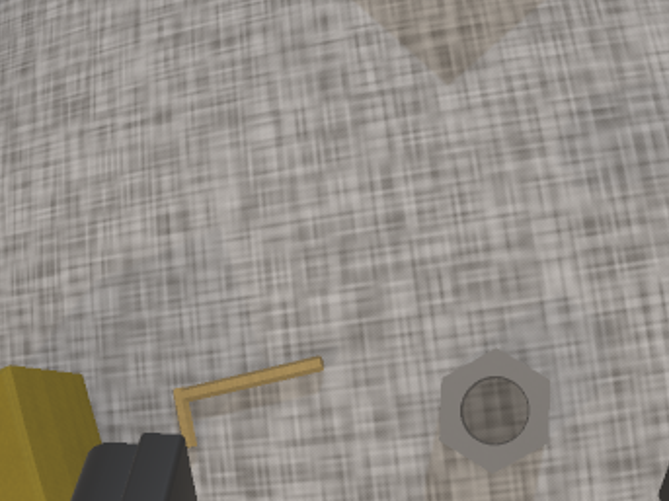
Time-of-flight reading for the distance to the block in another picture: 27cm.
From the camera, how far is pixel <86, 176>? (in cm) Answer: Around 17cm
